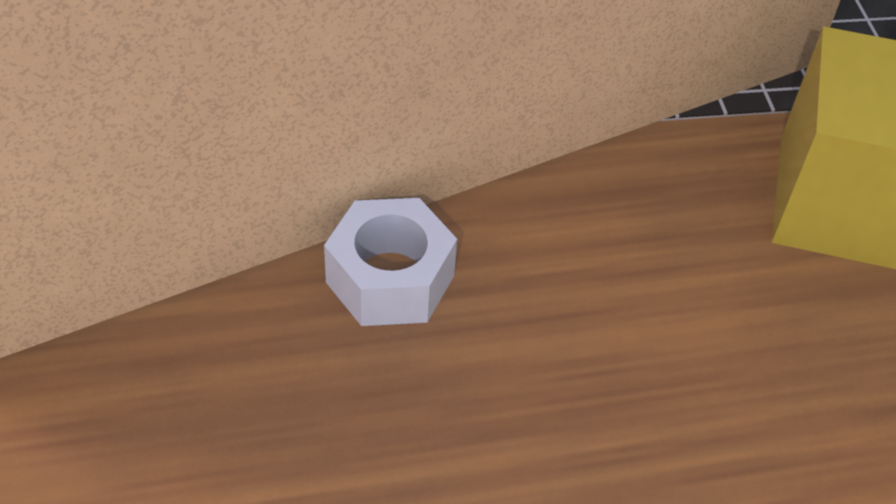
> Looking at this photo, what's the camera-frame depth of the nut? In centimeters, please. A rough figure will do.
around 34 centimeters
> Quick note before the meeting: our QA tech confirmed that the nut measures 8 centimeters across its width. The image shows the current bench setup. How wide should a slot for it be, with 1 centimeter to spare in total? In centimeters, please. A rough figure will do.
9 centimeters
